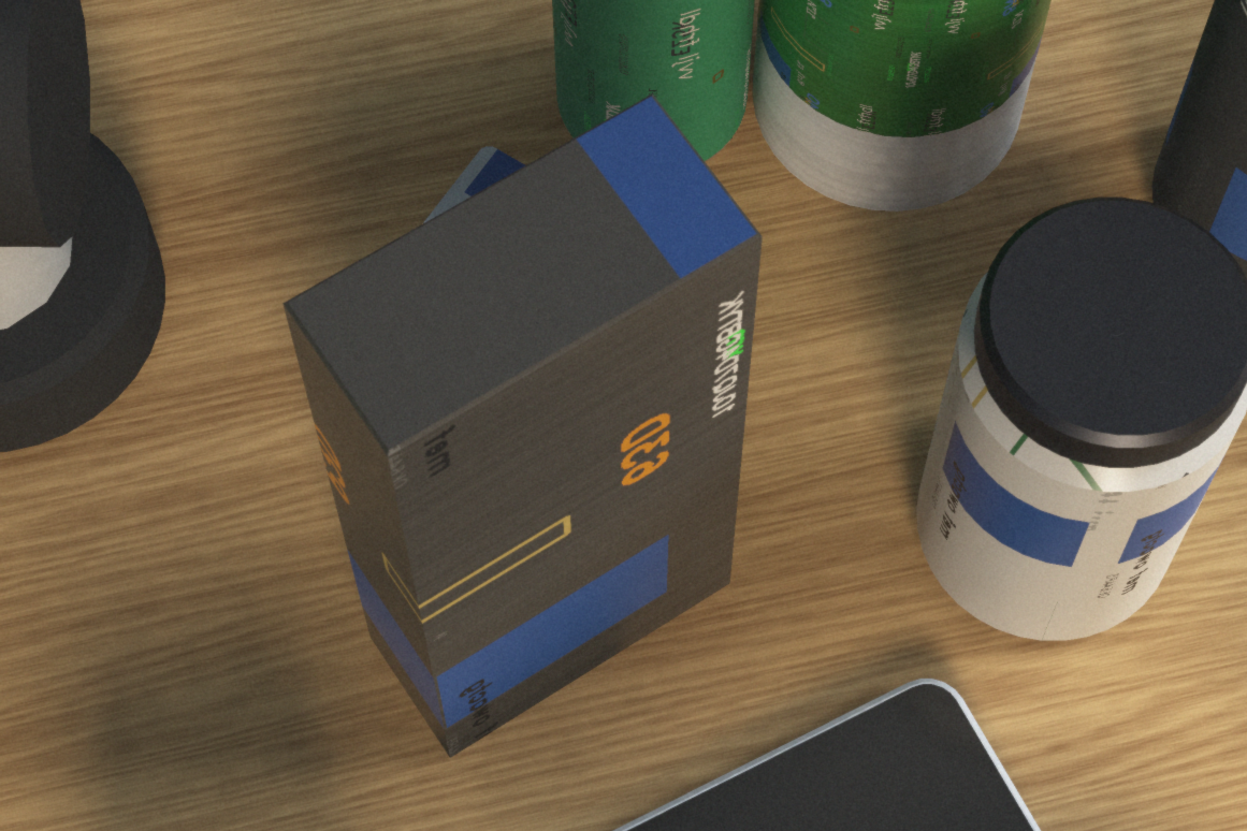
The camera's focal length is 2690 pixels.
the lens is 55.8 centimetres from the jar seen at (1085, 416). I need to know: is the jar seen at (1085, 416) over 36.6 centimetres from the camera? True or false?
true
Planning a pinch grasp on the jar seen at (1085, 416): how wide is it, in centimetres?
6.3
